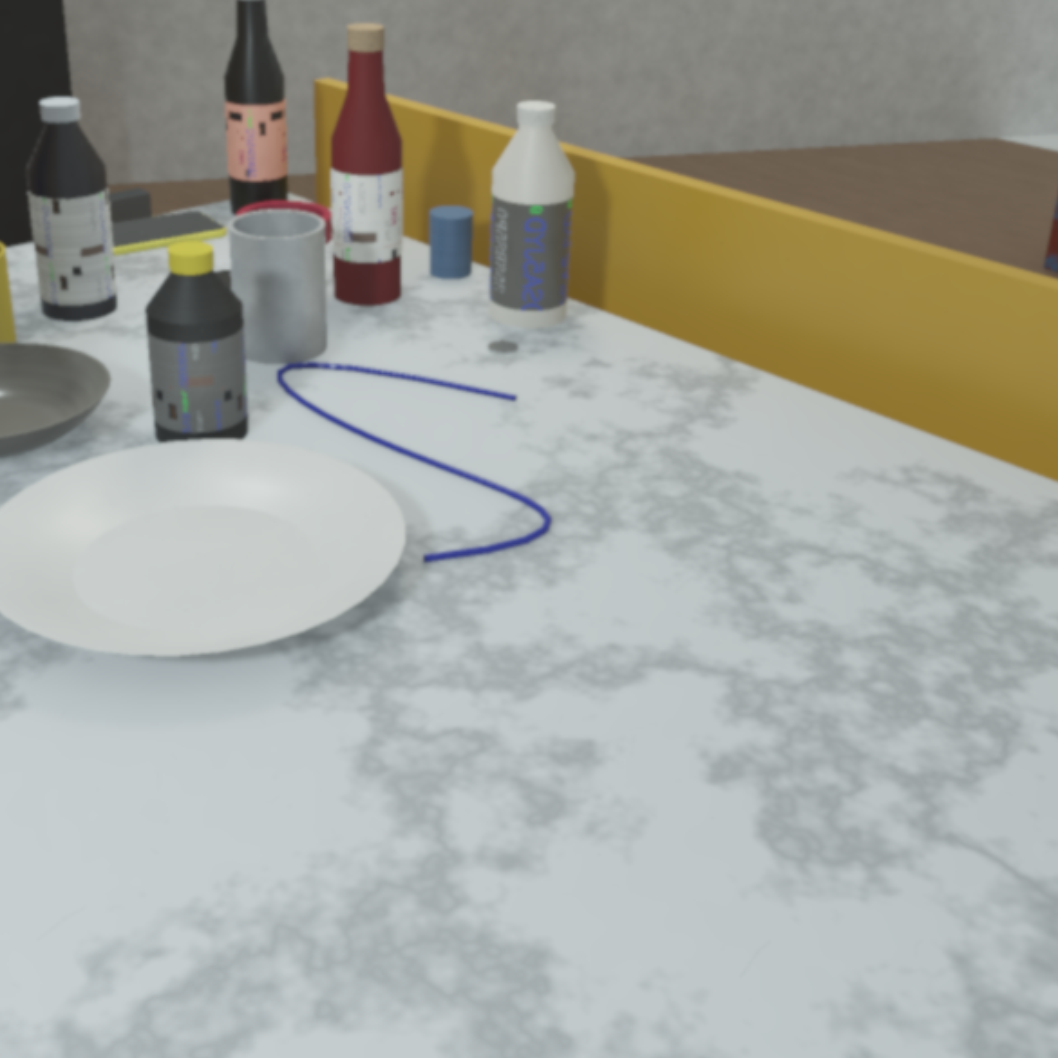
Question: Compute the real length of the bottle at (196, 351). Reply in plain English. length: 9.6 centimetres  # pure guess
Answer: close to 13.2 centimetres

